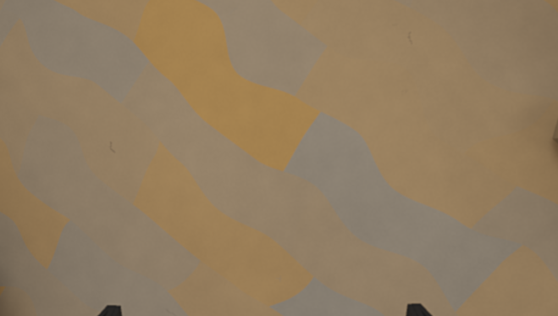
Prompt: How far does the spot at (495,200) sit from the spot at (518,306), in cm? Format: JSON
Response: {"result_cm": 3.5}

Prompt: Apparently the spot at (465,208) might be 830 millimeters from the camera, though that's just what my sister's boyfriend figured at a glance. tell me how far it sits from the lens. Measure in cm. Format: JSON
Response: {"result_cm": 15.4}

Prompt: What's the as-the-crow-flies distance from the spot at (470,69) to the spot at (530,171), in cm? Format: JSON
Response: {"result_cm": 3.7}

